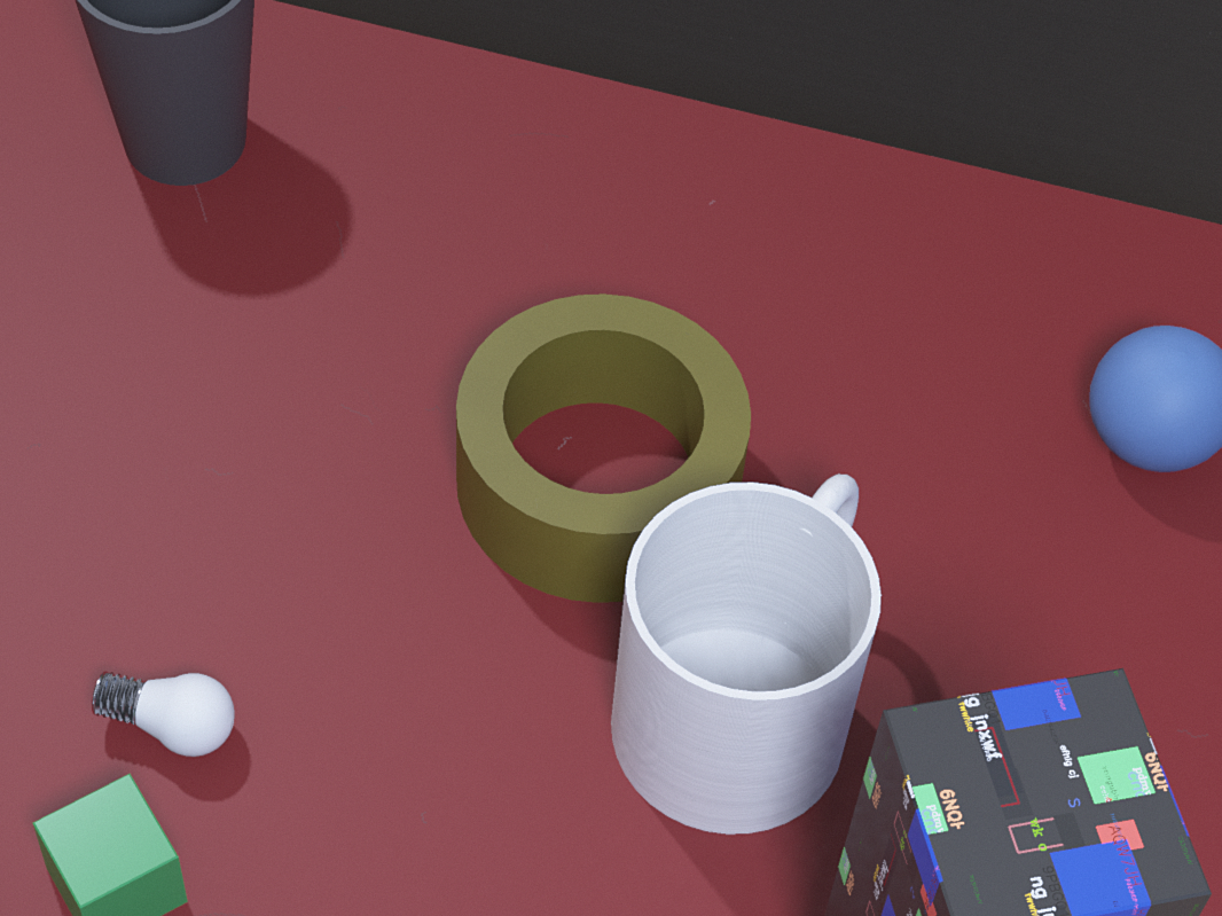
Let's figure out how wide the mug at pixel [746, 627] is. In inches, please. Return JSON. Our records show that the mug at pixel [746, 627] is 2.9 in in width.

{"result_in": 2.9}

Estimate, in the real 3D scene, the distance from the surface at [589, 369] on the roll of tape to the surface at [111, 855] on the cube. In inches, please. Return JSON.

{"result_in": 9.7}

